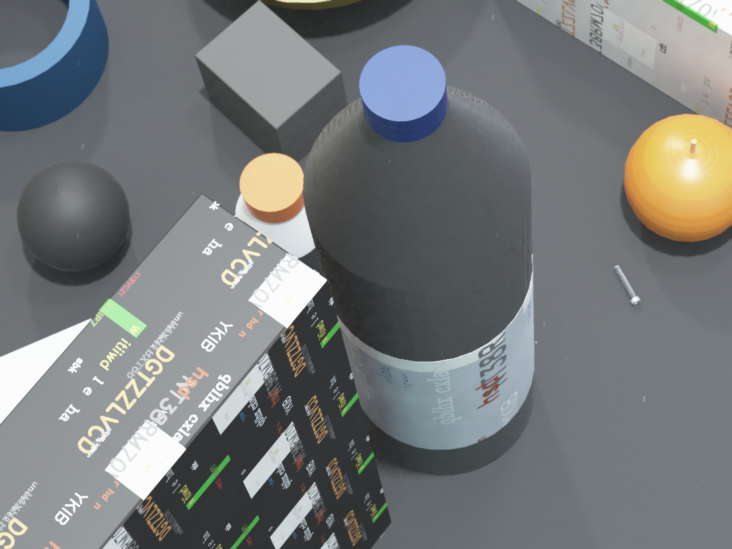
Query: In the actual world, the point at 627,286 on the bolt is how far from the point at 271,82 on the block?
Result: Around 20.7 cm, point to point.
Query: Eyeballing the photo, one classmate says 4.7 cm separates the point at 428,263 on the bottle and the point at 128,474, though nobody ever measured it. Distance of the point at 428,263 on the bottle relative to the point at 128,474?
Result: It's about 14.7 cm.
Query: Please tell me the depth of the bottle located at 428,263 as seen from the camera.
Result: Approximately 70.9 cm.
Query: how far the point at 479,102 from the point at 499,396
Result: Roughly 17.2 cm in a straight line.
